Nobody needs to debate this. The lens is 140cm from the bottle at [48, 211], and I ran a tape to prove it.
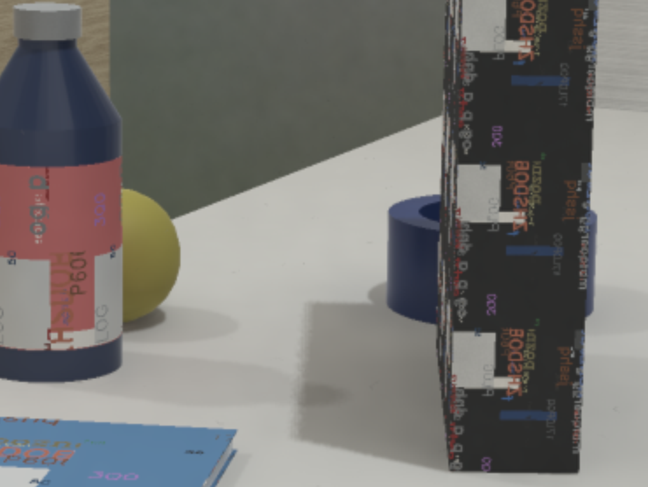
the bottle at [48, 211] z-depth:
140cm
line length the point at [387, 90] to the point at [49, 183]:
357cm
